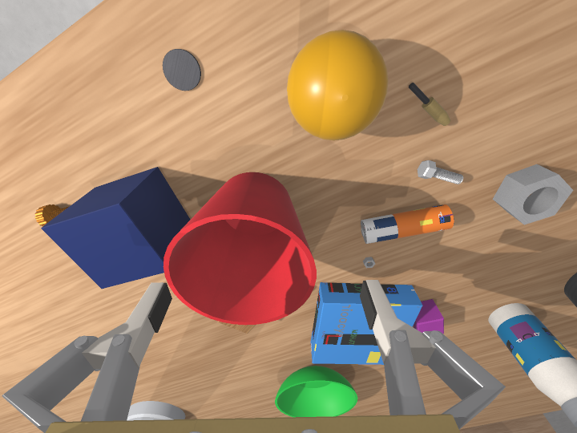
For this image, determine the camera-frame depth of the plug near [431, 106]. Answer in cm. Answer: roughly 18 cm
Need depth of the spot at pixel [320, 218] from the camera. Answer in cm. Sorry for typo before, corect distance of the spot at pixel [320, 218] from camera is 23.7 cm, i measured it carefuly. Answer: 23.7 cm
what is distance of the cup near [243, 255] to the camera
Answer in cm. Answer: roughly 22.2 cm
